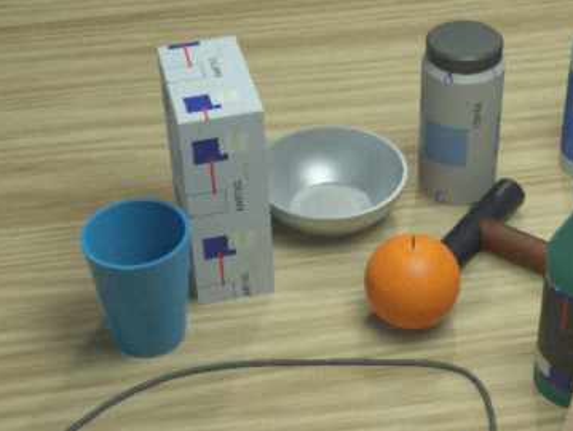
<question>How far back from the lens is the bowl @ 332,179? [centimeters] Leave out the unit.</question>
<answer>97.1</answer>
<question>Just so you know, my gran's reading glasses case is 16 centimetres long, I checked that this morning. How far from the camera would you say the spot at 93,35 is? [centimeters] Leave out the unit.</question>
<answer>117.7</answer>
